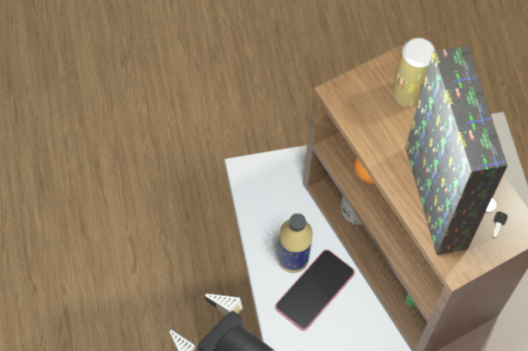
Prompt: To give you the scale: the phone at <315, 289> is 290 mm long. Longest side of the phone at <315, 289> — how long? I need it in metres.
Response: 0.29

